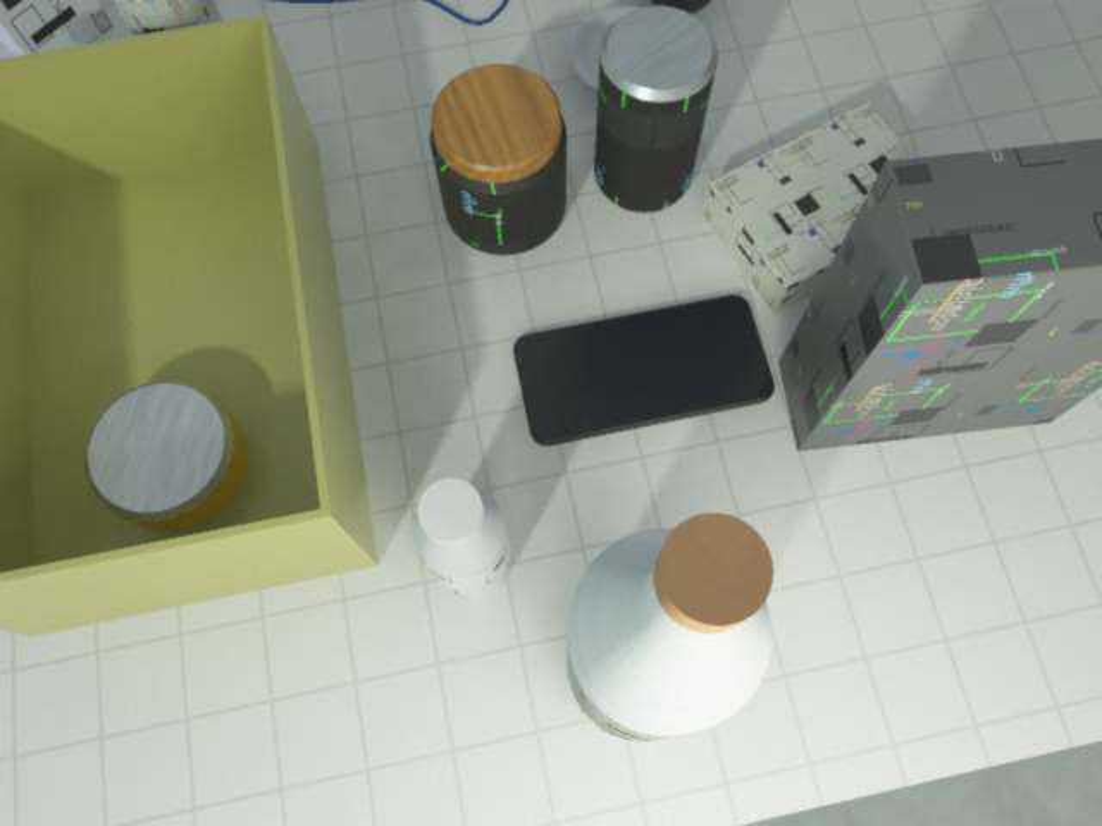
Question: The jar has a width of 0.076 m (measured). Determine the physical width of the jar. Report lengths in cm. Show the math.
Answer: True span = 7.6 cm (your figure)
So the width is 7.6 cm.
